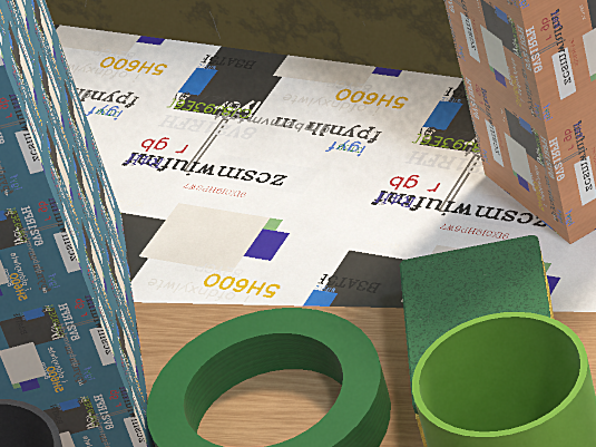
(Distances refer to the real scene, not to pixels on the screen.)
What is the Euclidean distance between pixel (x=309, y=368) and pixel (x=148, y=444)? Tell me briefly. Approximately 8.9 cm.
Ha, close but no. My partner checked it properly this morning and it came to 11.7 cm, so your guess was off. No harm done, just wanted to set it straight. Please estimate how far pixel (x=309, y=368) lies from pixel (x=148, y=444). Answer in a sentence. You said it's 11.7 cm.
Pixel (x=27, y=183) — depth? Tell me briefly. 147.7 cm from the camera.
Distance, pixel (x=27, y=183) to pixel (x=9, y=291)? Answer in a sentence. It comes to 7.7 cm.
